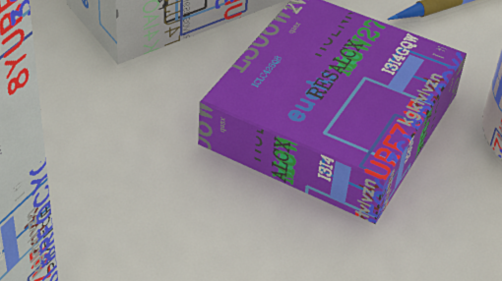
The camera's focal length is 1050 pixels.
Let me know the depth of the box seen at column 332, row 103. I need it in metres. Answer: 0.406 meters
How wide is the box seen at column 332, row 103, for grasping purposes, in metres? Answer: 0.081 meters
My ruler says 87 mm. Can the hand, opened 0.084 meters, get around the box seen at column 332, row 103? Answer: no
